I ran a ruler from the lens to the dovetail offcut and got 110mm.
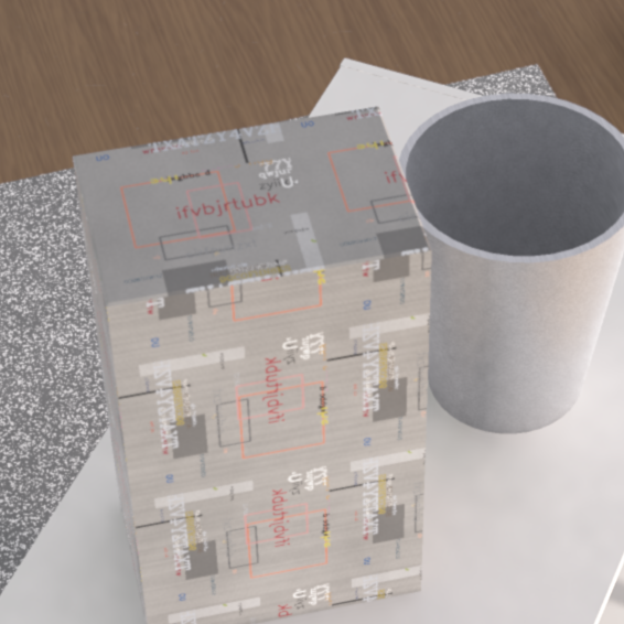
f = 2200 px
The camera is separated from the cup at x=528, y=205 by 821mm.
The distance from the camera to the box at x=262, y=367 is 668mm.
